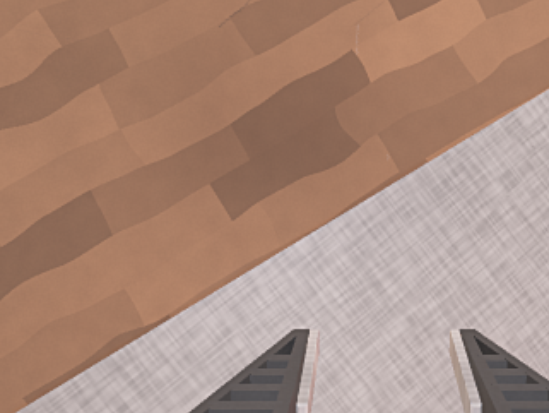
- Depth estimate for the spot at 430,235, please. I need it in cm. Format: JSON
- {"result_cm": 25.4}
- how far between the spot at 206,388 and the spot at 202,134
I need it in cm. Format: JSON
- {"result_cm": 8.8}
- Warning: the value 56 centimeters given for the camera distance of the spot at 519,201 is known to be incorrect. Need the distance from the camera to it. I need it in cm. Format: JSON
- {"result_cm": 25.6}
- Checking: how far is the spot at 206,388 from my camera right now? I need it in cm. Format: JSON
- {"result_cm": 24.6}
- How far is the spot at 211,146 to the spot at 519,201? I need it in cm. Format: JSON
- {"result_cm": 11.8}
